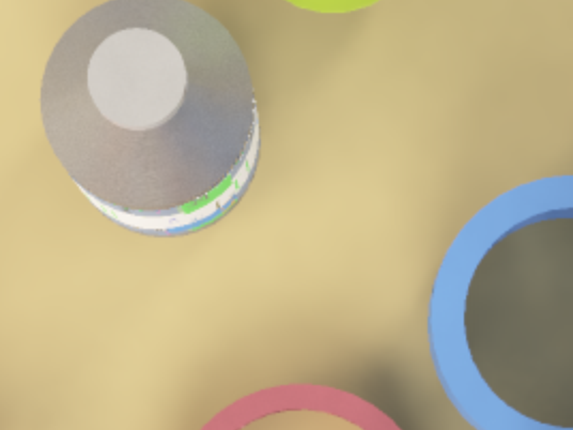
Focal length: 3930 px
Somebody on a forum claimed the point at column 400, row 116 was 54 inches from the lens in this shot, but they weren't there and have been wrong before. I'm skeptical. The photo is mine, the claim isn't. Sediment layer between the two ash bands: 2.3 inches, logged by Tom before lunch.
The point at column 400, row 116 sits 55.3 inches from the camera.
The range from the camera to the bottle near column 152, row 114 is 46.9 inches.
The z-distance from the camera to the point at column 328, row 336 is 55.1 inches.
